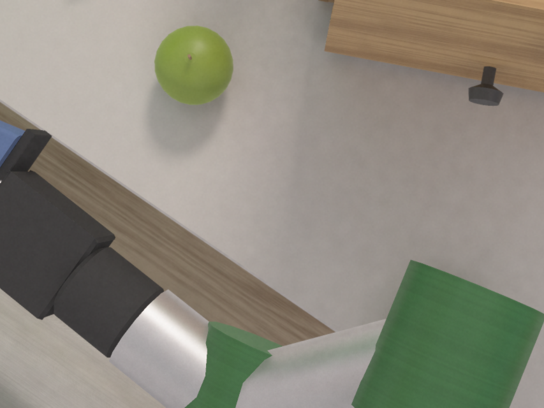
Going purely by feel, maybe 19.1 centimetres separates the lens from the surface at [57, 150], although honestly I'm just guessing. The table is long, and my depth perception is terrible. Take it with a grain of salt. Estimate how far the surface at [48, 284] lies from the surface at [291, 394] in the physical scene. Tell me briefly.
About 15 centimetres, straight-line.
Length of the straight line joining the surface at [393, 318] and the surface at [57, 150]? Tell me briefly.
115.8 centimetres or so.
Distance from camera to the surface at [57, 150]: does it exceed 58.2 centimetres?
yes
